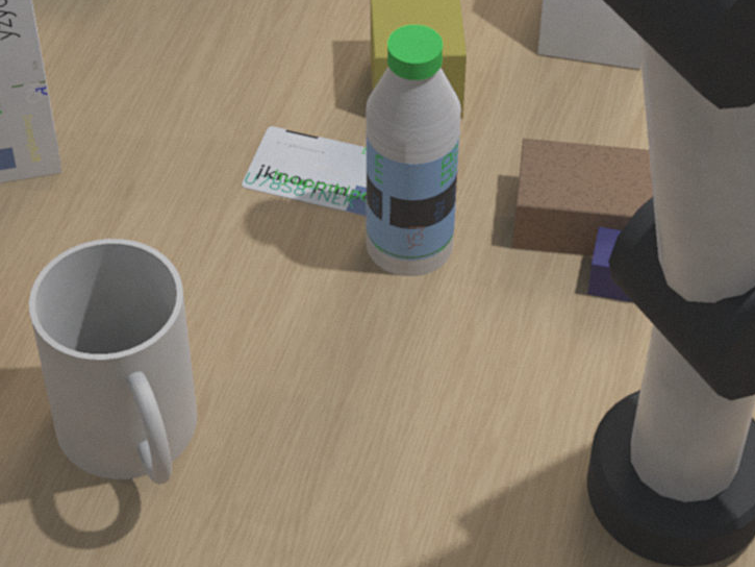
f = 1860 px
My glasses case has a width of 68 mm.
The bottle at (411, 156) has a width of 51 mm.
